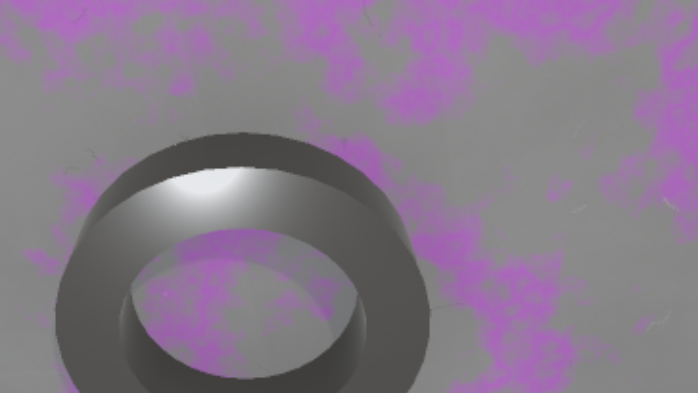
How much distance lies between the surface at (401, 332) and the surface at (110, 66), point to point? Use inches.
approximately 4.7 inches
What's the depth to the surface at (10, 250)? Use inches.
approximately 9.8 inches
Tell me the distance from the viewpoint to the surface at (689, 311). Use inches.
approximately 11.3 inches
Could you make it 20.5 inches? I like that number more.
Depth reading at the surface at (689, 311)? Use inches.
approximately 11.3 inches
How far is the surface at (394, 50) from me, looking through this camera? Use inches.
approximately 9.1 inches
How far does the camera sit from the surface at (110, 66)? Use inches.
approximately 8.8 inches
